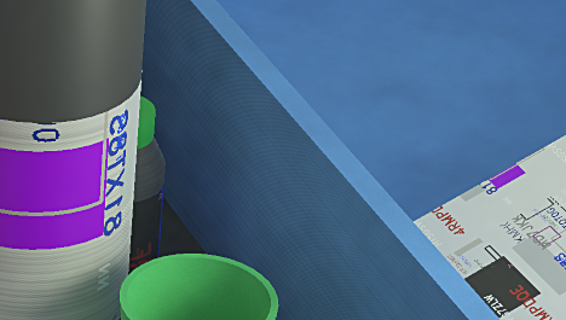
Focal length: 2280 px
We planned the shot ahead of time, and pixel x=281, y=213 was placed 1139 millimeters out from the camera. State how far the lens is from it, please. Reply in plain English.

That's 1139 millimeters.

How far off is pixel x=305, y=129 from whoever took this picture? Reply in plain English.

That's 1100 millimeters.

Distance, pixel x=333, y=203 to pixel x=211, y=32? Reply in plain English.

Straight line: 145 millimeters.

